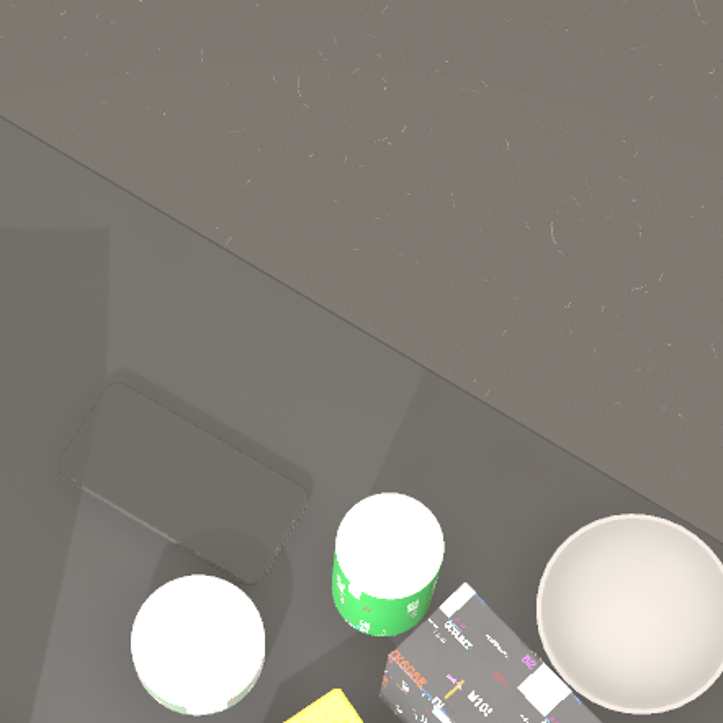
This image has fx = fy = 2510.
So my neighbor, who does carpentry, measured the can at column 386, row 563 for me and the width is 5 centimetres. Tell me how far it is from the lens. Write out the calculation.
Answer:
True size ≈ 5.0 cm (as stated)
Opposite edges: (334, 559), (439, 569)
Apparent size = √((439 − 334)² + (569 − 559)²) = 105 px
Distance = focal length × true size ÷ apparent size = 2510 × 5.0 ÷ 105 = 119.5 cm
